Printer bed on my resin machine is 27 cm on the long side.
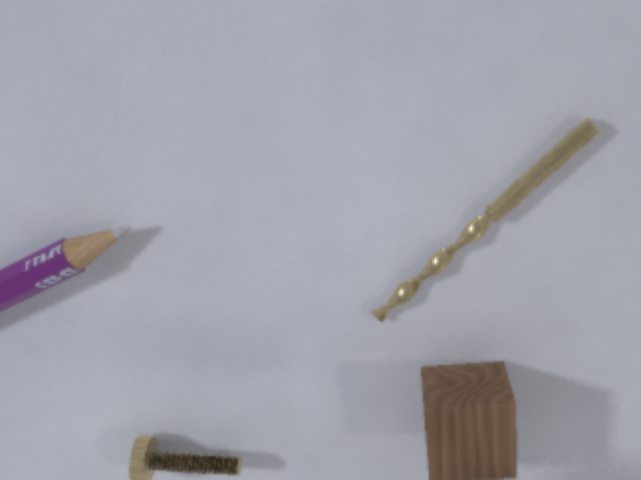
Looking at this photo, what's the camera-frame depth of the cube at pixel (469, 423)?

The distance from the camera to the cube at pixel (469, 423) is 15.7 cm.

